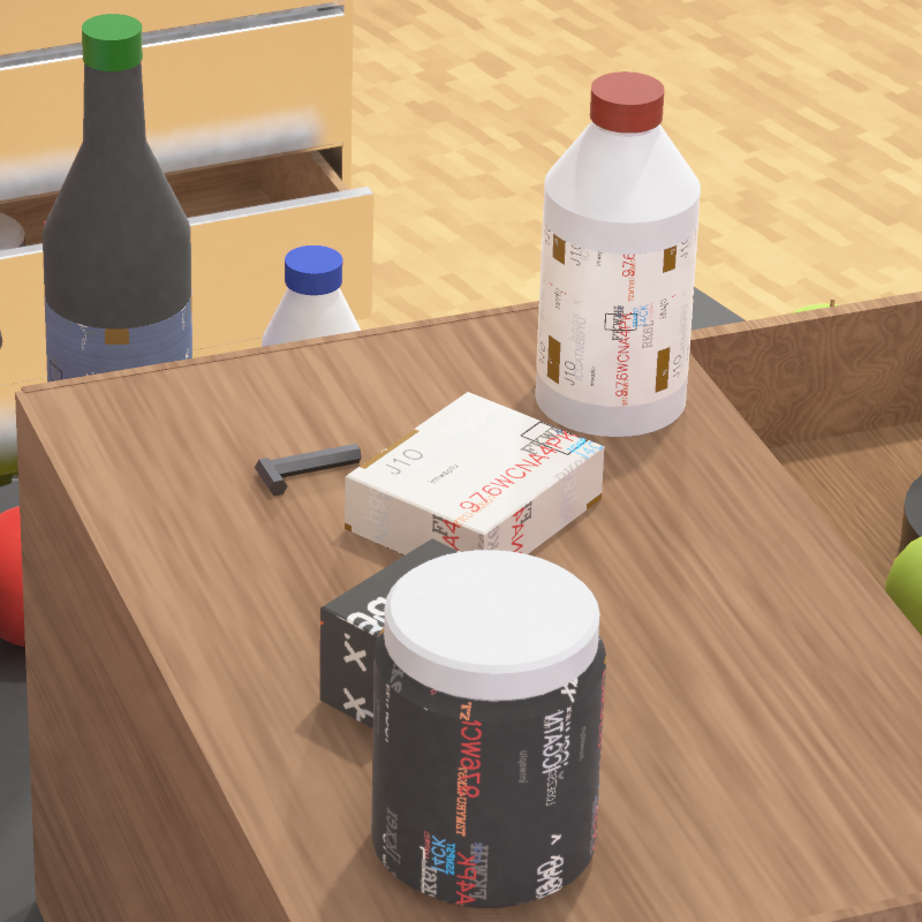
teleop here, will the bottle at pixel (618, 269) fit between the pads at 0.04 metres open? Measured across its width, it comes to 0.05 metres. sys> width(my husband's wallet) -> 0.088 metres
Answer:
No
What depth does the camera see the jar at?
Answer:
1.04 metres
